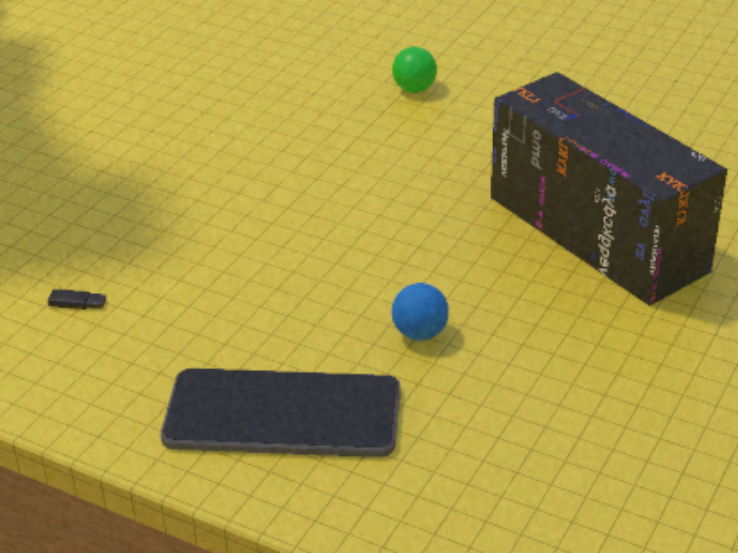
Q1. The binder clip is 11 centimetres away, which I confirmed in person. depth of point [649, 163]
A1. About 100.5 centimetres

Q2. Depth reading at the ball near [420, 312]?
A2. About 97.5 centimetres

